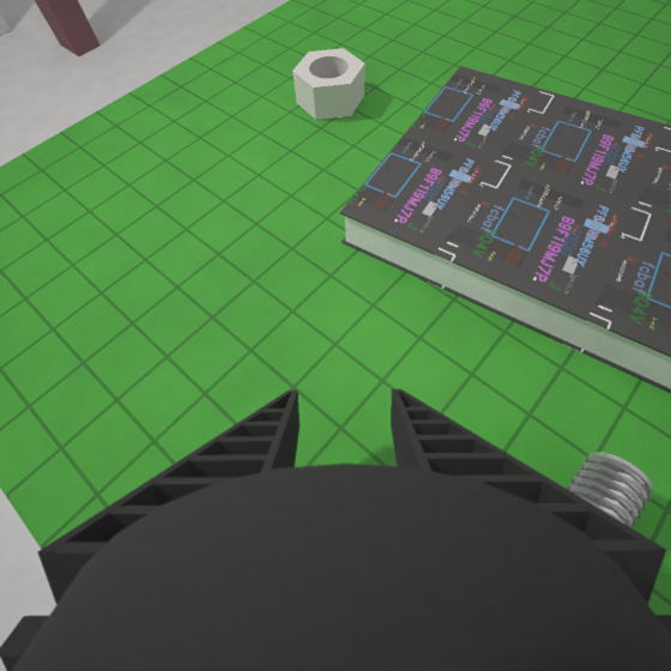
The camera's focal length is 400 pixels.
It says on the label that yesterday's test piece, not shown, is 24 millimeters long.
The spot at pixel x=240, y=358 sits 179 millimeters from the camera.
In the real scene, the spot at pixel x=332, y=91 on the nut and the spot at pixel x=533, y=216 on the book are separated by 142 millimeters, point to point.
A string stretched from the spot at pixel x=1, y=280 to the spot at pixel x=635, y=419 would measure 298 millimeters.
